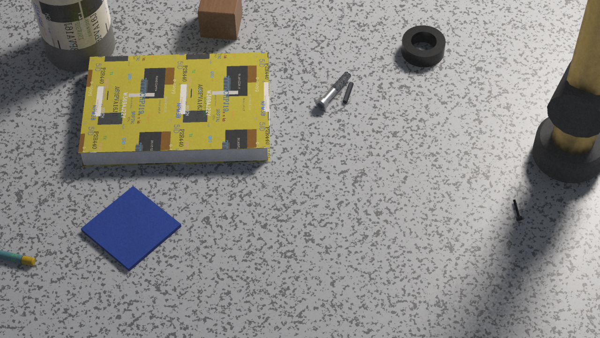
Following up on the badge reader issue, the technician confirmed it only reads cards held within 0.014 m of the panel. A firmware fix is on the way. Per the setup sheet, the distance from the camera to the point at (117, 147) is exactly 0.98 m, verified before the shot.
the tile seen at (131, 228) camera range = 0.95 m.
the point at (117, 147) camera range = 0.98 m.
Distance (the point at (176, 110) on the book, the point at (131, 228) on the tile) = 0.12 m.
